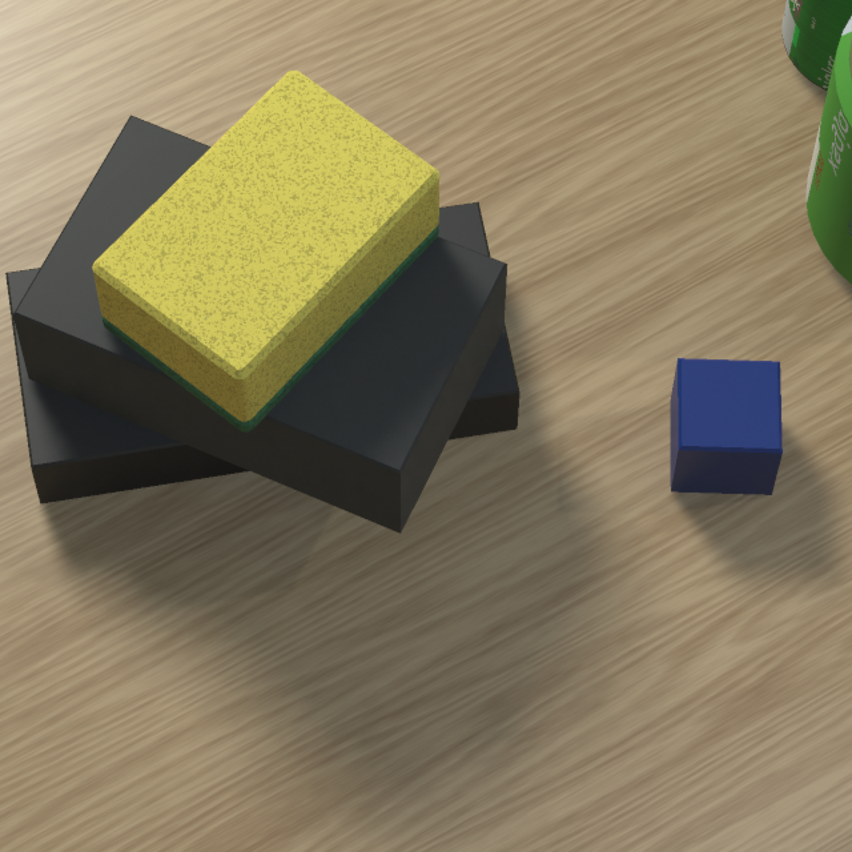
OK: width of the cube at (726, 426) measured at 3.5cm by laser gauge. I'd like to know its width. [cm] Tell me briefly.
The cube at (726, 426) measures 3.5cm across.
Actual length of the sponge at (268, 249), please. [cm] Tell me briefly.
The overall length of the sponge at (268, 249) works out to 9.9cm.
